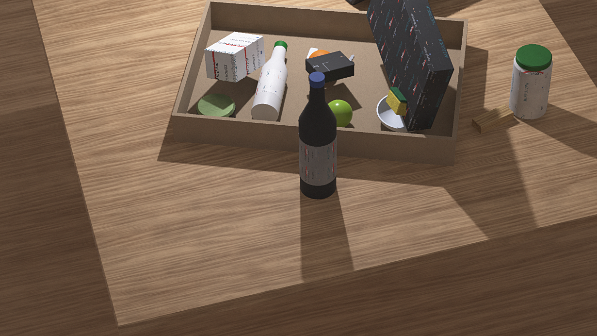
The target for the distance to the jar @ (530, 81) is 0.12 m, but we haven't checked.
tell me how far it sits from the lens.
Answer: 3.12 m
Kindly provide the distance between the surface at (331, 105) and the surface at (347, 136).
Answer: 0.1 m
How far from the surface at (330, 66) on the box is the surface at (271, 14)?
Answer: 0.27 m
